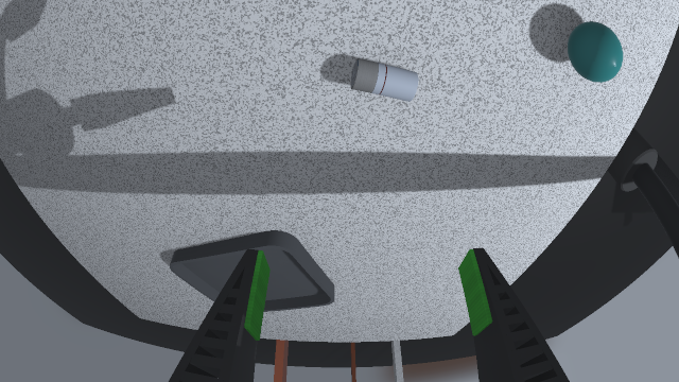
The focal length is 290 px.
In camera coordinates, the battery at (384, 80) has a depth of 21 cm.
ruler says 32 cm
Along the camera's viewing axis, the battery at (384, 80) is 32 cm out.
